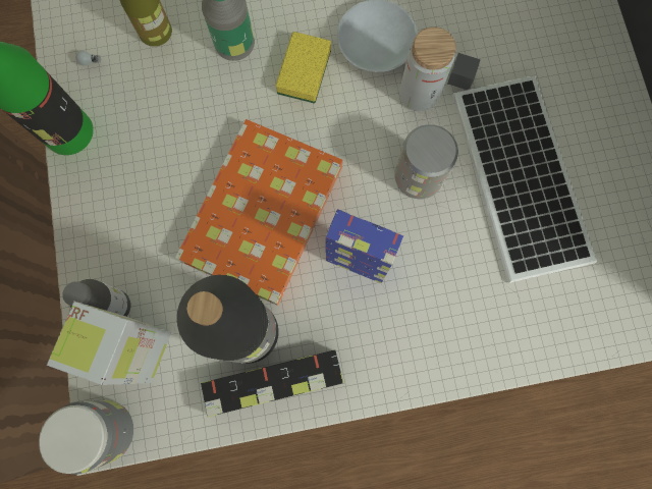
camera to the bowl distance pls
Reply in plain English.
About 95.3 centimeters from the camera.

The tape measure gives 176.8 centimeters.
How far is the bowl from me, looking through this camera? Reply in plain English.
You said it's 176.8 centimeters.

